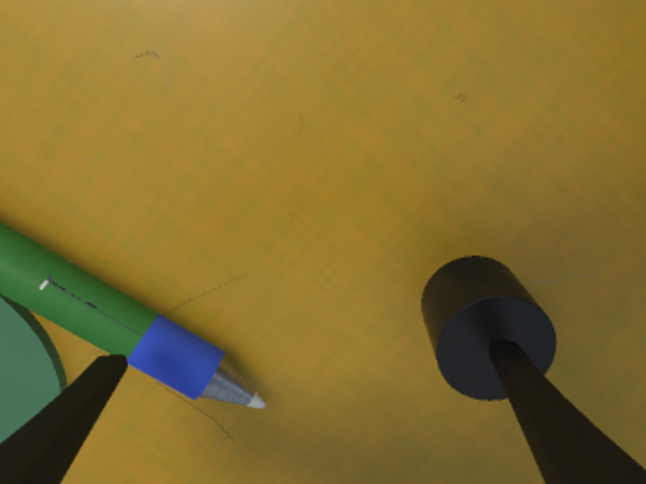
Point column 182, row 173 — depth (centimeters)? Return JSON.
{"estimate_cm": 14.4}
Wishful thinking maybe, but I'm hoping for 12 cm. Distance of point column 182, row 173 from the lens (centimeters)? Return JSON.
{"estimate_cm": 14.4}
